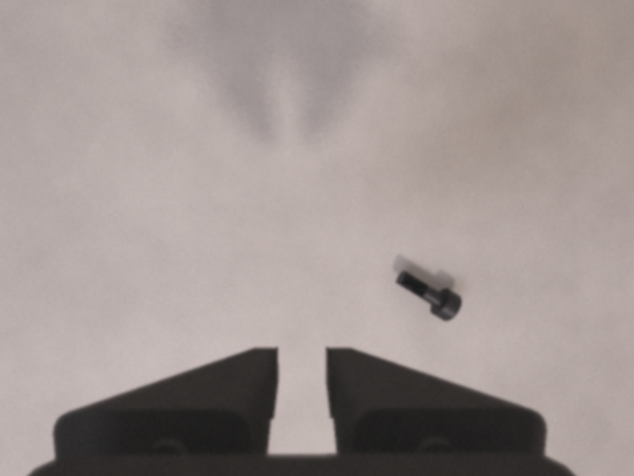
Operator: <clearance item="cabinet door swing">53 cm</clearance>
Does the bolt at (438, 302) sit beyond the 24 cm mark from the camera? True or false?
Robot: False.
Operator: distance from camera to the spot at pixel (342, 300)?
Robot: Around 20 cm.
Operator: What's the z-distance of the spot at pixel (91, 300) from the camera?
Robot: Around 19 cm.
